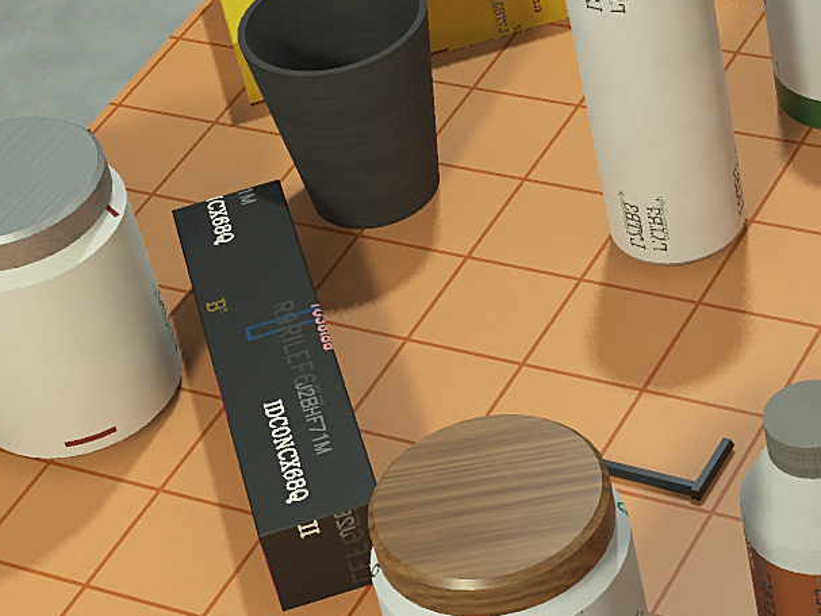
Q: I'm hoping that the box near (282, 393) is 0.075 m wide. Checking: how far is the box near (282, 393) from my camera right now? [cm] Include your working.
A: Physical size ≈ 4.3 cm
Edges: (224, 411), (341, 377)
Apparent size = sqrt((341 - 224)^2 + (411 - 377)^2) = 122 px
Focal length ≈ 2790 px
Distance = focal length * physical size / apparent size = 2790 * 4.3 / 122 = 98.3 cm
